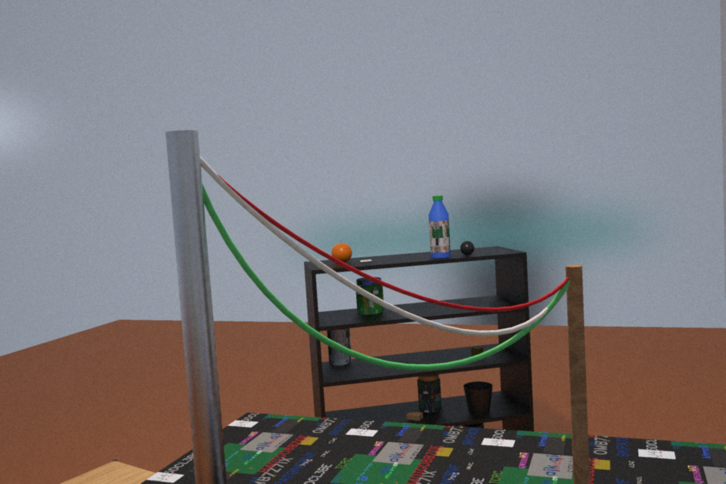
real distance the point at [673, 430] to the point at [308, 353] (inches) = 89.3
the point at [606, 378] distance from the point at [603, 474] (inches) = 110.7
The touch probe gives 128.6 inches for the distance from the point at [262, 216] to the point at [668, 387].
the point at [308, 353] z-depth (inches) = 171.5
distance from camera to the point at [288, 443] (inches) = 38.9
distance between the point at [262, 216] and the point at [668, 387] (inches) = 128.6
